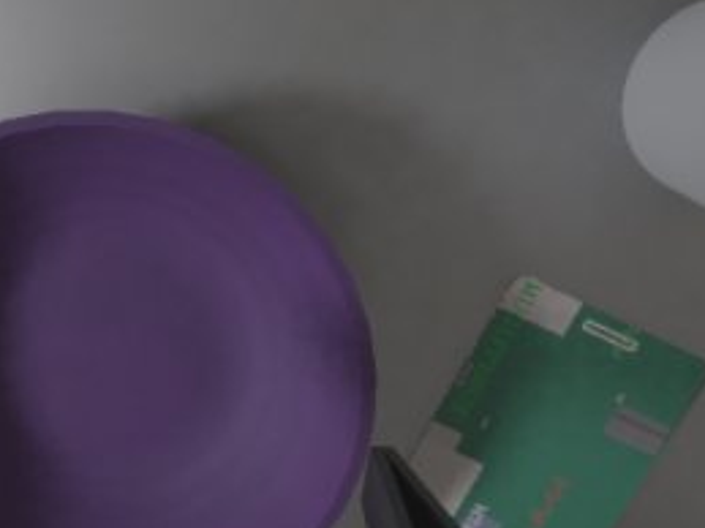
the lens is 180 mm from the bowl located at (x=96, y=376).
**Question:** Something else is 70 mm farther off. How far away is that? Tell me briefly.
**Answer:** That would be 250 mm.

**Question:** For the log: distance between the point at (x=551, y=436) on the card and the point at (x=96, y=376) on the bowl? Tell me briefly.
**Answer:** 104 mm

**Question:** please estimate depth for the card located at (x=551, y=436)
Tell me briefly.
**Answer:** That's 203 mm.

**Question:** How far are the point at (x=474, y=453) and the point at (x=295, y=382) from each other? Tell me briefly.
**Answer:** It comes to 48 mm.

